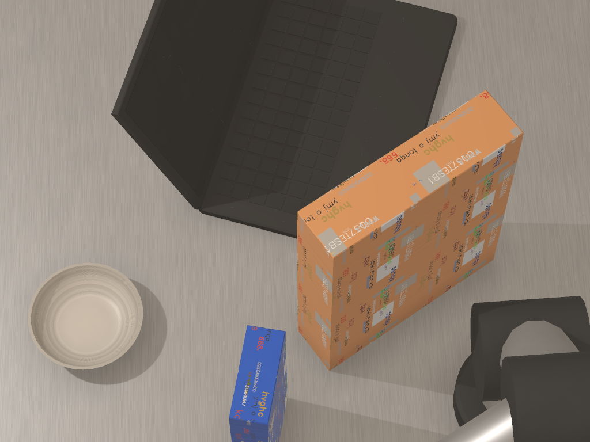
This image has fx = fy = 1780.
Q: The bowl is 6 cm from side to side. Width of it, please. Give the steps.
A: Physical span ≈ 6.0 cm (as stated)
So the width is 6.0 cm.
